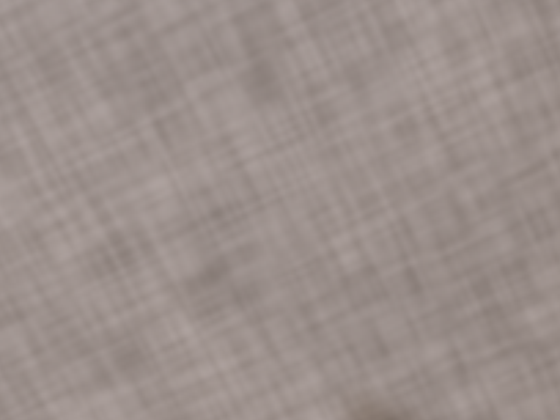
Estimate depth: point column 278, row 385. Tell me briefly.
It's about 0.226 meters away.
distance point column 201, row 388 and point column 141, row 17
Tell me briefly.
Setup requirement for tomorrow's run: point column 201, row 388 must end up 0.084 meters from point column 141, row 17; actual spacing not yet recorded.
Roughly 0.081 meters.
